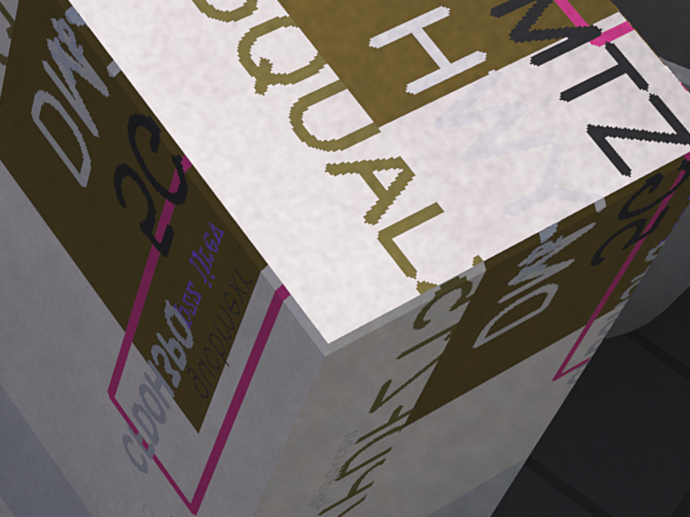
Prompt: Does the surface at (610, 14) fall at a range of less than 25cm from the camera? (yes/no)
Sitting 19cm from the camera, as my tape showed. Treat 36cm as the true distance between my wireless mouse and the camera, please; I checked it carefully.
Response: yes

